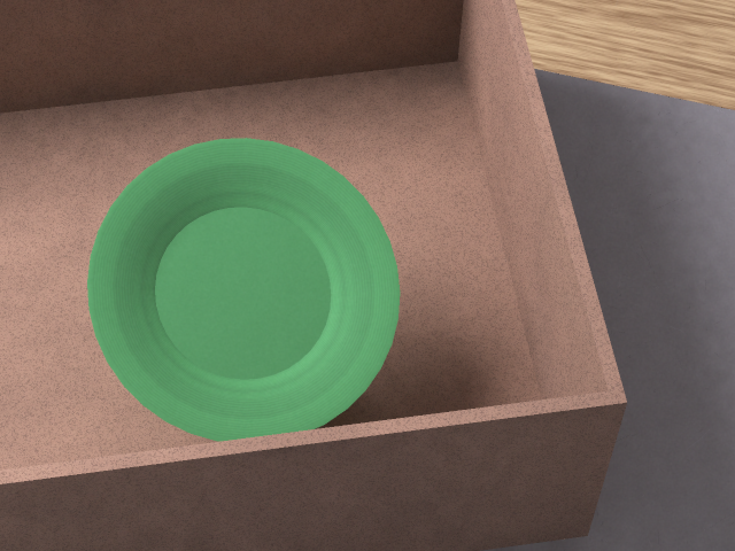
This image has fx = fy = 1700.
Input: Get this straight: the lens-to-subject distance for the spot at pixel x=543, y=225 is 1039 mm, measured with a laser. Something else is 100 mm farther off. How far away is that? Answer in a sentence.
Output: Going by the figure you gave, it's 1139 mm.
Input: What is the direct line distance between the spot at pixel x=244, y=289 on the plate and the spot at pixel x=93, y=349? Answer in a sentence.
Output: I get 143 mm.
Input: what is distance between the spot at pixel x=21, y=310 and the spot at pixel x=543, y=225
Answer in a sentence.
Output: I get 362 mm.
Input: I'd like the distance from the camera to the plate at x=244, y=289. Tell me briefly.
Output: 1043 mm.
